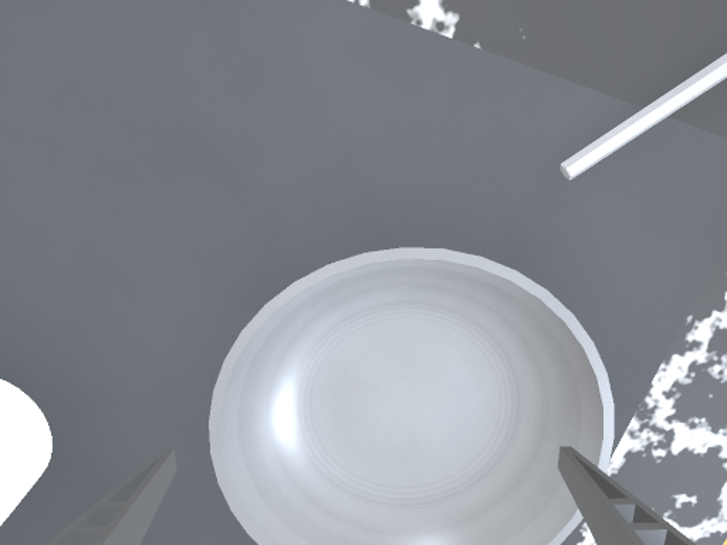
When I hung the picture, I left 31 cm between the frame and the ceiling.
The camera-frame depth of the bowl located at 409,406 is 15.8 cm.
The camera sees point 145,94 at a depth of 13.7 cm.
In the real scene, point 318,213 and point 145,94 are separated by 6 cm, point to point.
